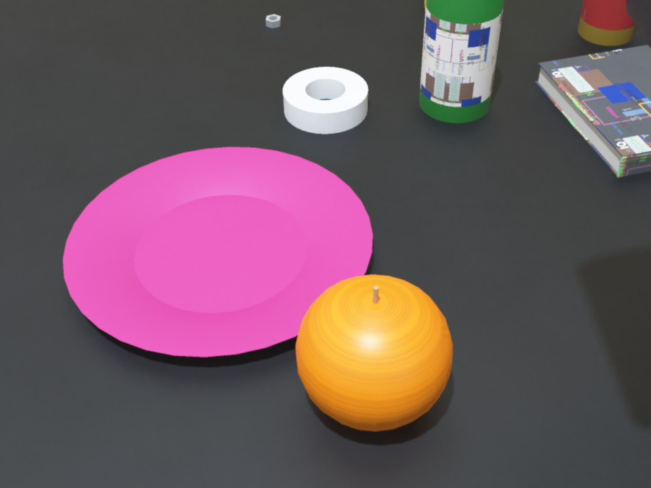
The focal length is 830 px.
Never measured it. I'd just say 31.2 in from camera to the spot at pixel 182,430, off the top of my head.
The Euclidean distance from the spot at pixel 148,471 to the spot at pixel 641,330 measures 11.4 in.
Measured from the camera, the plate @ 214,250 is 21.2 in away.
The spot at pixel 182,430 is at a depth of 17.4 in.
